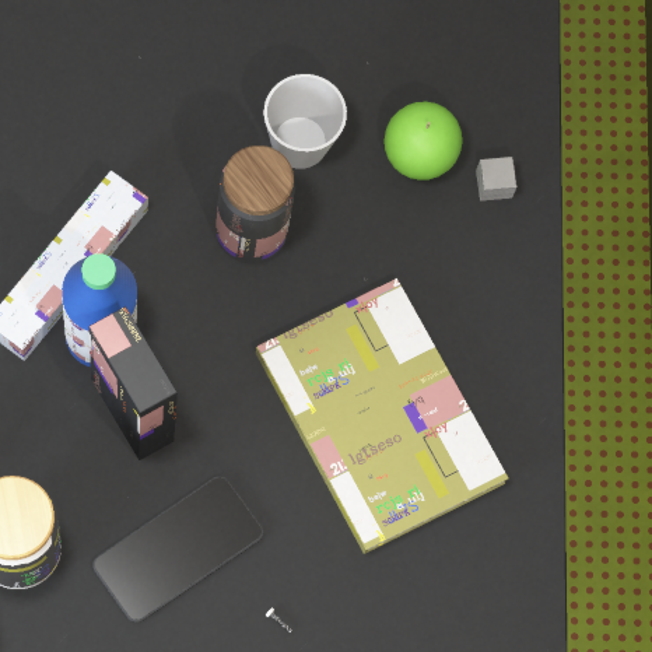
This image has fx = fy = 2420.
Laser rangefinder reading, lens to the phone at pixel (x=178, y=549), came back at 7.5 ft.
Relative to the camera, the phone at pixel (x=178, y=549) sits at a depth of 7.5 ft.
